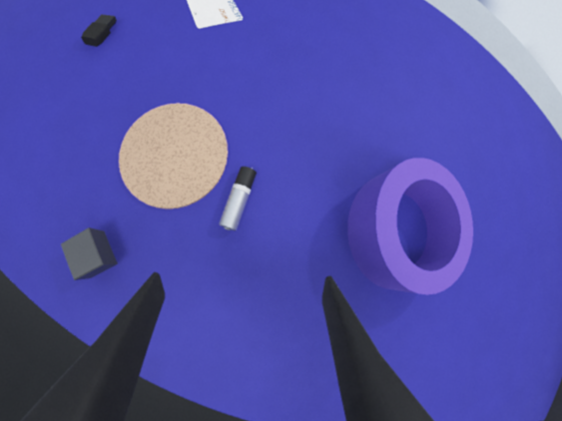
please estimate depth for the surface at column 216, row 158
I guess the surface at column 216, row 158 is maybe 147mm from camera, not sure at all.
Around 213mm.

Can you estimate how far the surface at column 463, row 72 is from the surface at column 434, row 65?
Around 74mm.

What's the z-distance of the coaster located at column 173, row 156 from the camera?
Around 206mm.

